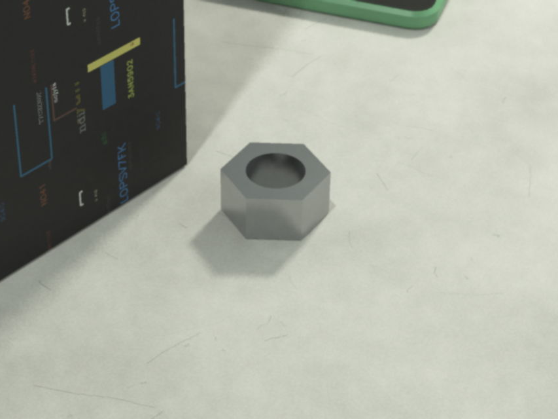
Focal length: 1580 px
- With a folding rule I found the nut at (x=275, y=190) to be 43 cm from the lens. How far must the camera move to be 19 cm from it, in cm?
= 24
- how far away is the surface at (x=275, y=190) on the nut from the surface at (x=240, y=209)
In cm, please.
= 1
